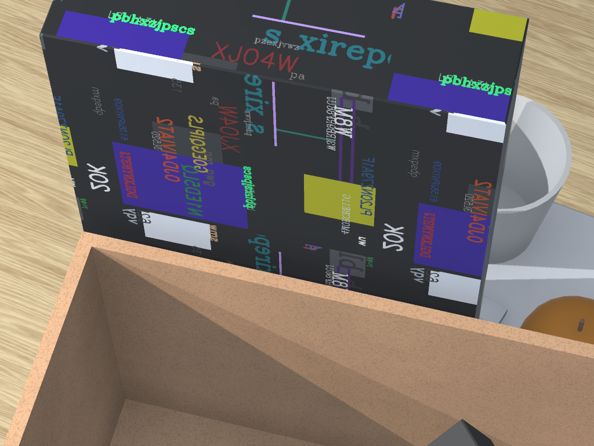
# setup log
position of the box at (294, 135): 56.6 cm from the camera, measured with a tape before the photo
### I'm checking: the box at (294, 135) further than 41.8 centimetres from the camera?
Yep.

